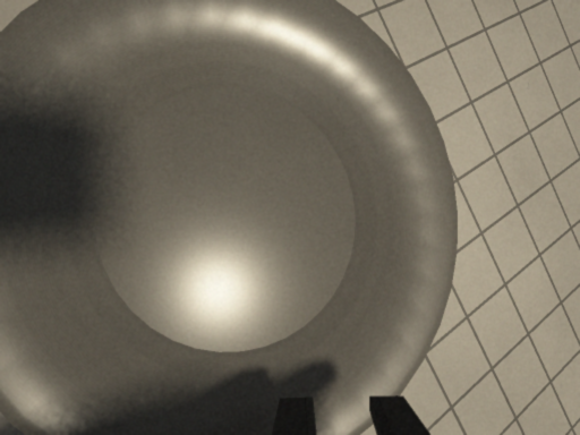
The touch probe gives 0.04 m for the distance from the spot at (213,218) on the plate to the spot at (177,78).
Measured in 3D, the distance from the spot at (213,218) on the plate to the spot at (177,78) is 0.04 m.
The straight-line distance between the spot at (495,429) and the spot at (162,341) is 0.13 m.
